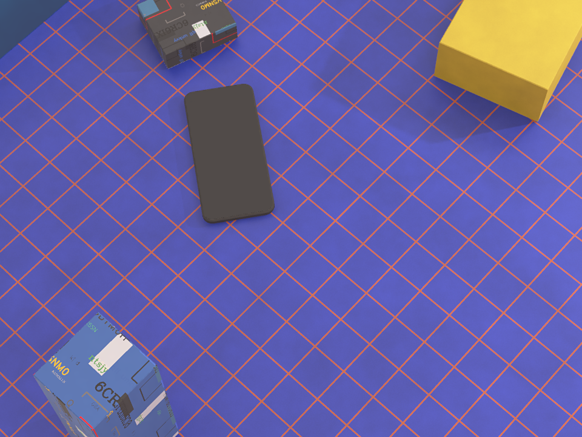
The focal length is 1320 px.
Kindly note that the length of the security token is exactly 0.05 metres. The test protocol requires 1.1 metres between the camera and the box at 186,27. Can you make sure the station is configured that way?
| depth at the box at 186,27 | 1.39 metres. |
